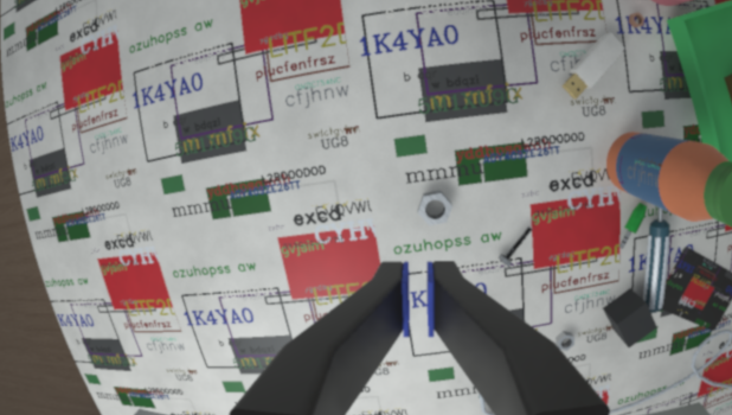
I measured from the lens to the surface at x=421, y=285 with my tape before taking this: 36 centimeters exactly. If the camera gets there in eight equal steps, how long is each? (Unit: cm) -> 4.5cm.
